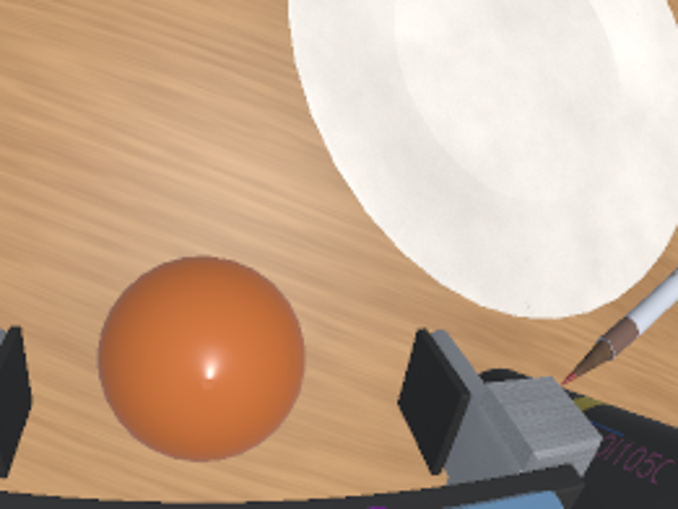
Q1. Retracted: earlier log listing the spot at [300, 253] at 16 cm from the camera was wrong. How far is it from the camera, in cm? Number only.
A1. 21

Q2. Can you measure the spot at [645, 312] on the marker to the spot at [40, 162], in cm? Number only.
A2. 29

